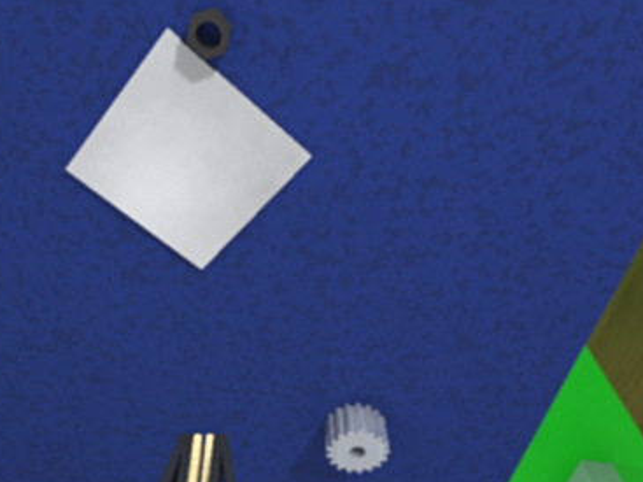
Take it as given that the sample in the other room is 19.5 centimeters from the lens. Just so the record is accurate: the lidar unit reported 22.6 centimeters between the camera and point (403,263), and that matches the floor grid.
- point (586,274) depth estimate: 23.2 centimeters
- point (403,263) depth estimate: 22.6 centimeters
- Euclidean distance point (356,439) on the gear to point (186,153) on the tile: 13.6 centimeters
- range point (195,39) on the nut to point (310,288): 9.8 centimeters
